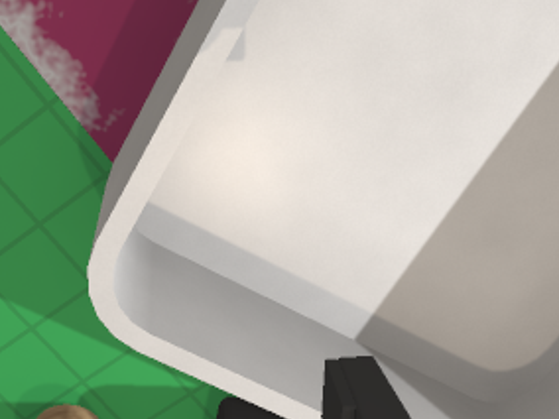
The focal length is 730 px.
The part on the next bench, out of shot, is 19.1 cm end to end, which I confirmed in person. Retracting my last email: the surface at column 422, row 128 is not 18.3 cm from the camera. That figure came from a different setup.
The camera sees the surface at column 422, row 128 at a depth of 25 cm.
